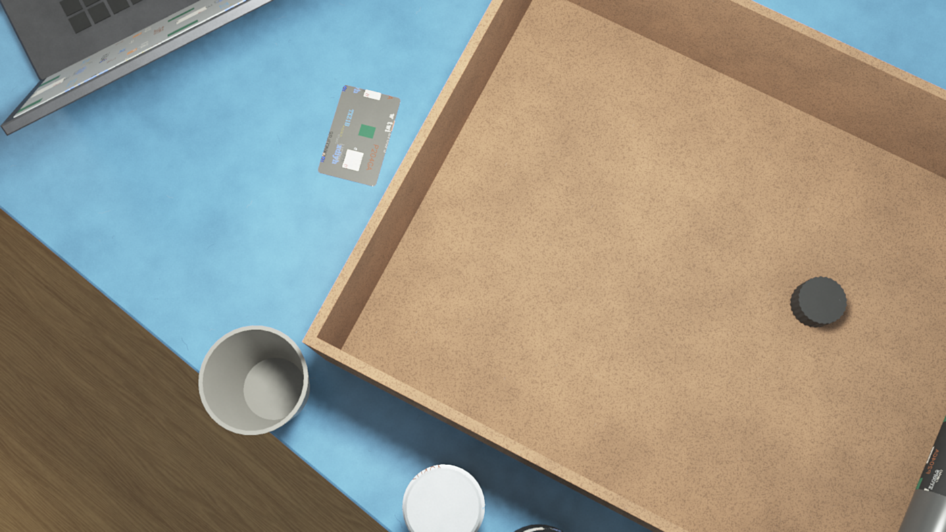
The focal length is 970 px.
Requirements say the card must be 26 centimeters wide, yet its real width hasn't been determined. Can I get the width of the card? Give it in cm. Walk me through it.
Distance from the camera ≈ 86.8 cm
Edge pixels: (330, 127), (387, 143)
Size in pixels = √((387 - 330)² + (143 - 127)²) = 59 px
True size = distance from the camera × size in pixels / focal length = 86.8 × 59 / 970 = 5.3 cm
